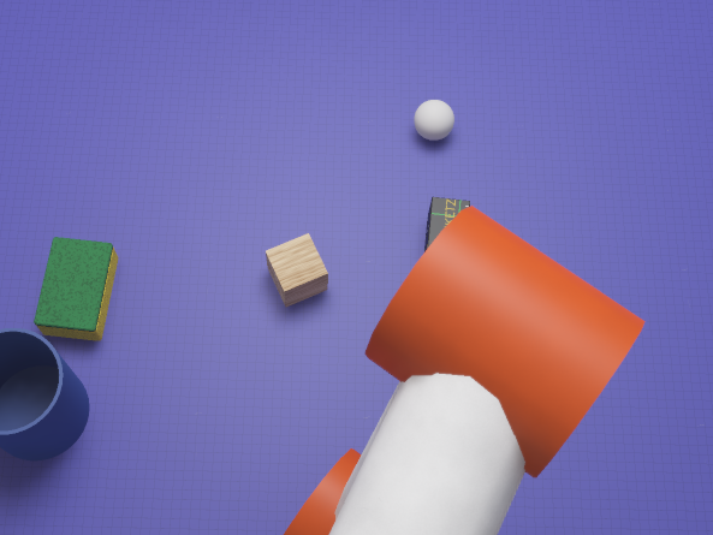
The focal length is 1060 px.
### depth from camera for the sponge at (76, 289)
~95.4 cm

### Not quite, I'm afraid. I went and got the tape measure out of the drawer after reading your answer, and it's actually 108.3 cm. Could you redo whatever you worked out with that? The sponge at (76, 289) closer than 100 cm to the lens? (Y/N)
N

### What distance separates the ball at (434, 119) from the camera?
~116.4 cm

